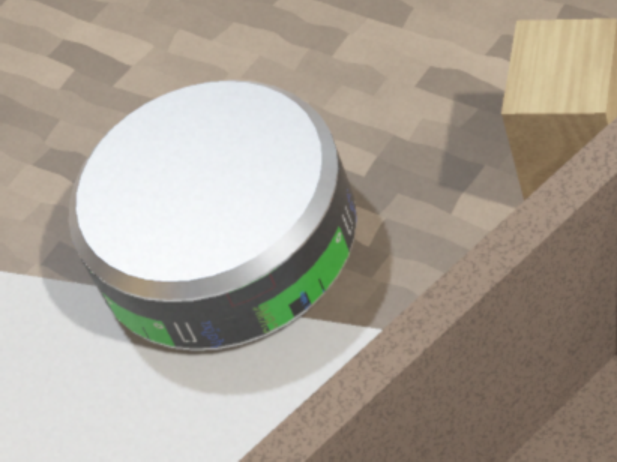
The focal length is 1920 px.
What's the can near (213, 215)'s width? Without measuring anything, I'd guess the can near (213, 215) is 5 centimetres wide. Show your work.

Depth ≈ 58.0 cm
Opposite edges: (91, 276), (338, 153)
Size in the image = √((338 − 91)² + (276 − 153)²) = 276 px
Real size = depth × size in the image / focal length = 58.0 × 276 / 1920 = 8.3 cm
